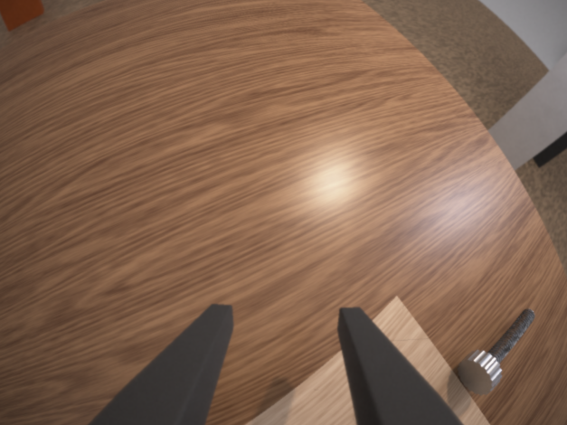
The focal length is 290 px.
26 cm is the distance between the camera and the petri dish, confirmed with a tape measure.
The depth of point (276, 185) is 16.5 cm.
